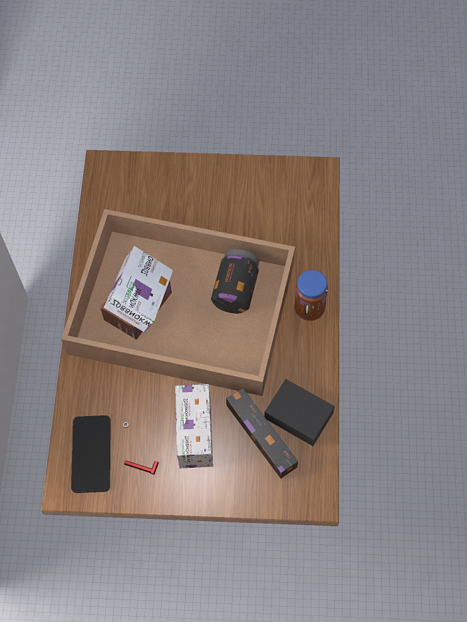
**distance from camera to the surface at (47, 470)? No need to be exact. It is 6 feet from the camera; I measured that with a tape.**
6 feet.

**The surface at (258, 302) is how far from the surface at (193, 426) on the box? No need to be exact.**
I get 1 foot.

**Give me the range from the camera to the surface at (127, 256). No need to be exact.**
6 feet.

